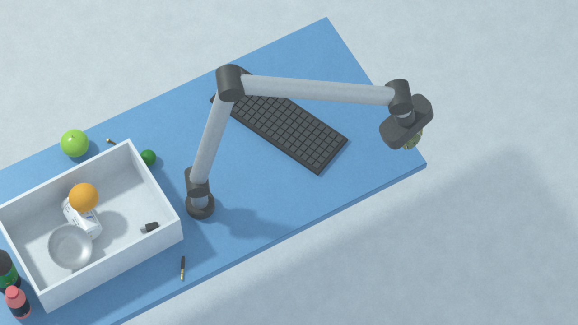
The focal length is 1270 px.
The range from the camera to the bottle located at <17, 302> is 2.98 metres.
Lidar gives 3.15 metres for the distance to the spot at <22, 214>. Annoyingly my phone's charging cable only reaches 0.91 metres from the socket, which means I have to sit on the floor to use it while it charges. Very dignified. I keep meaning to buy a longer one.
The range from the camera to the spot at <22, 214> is 3.15 metres.
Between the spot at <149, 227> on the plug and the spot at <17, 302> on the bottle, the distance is 0.38 metres.
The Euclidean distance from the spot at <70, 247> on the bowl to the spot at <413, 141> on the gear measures 0.87 metres.
